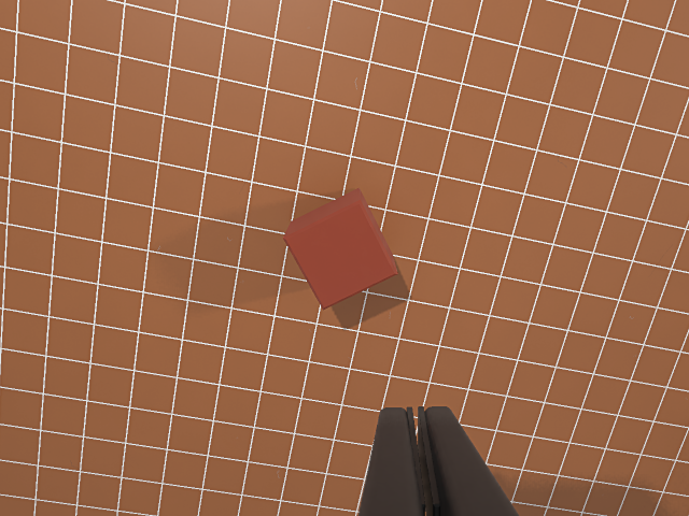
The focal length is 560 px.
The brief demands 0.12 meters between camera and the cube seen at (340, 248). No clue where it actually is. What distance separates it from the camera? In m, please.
0.206
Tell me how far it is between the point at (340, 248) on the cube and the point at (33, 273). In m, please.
0.133
